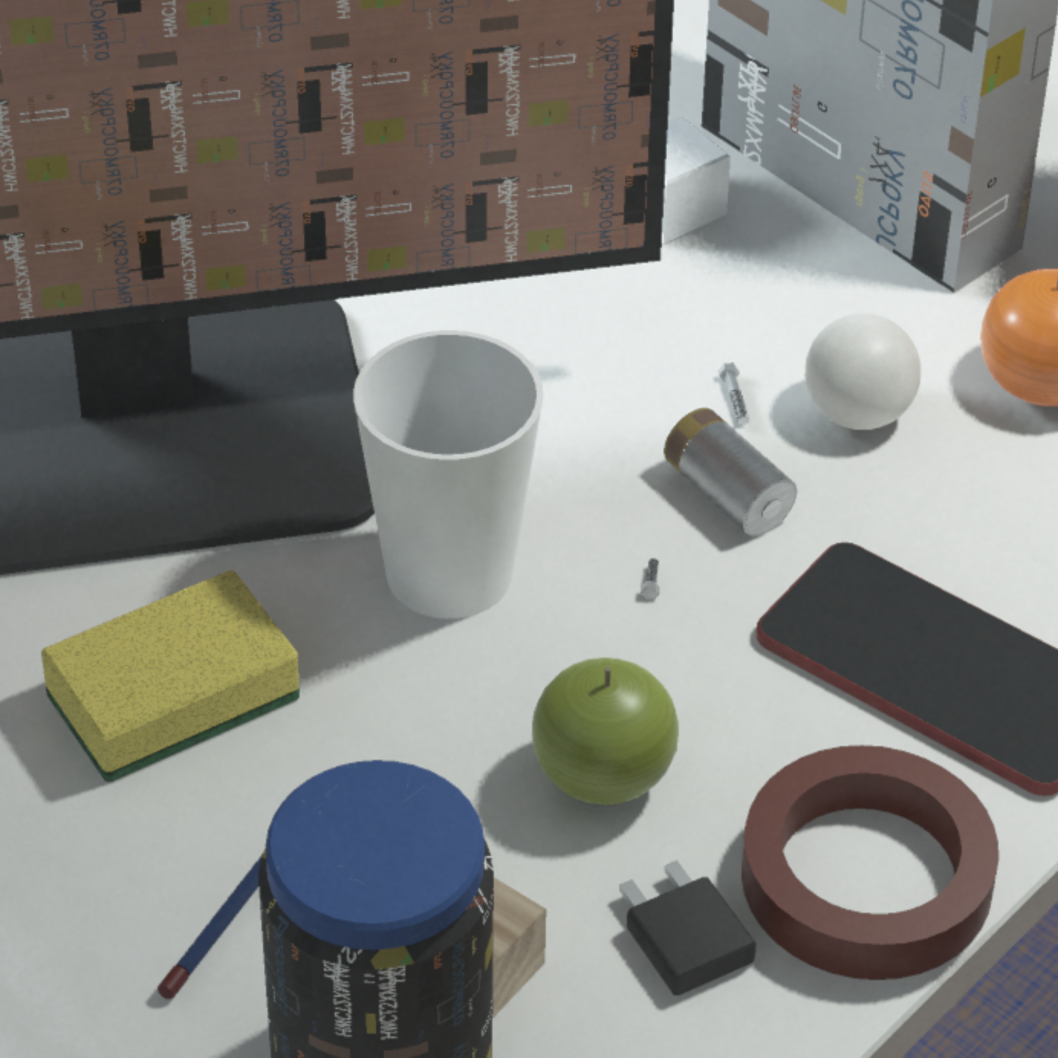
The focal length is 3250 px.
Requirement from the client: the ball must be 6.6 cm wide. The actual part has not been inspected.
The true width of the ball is 5.6 cm.
